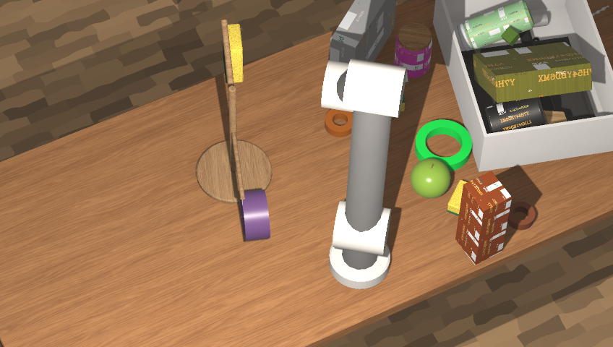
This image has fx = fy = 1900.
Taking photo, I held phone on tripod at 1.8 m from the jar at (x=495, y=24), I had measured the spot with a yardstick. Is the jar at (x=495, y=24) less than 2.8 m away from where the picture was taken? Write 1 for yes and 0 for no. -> 1
